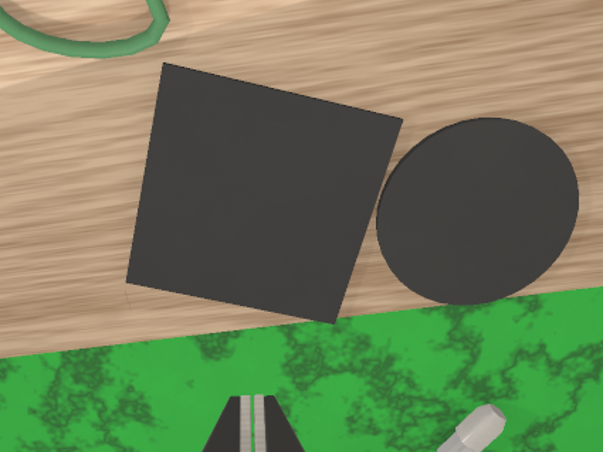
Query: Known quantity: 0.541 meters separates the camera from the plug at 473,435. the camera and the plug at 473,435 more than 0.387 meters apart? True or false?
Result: true
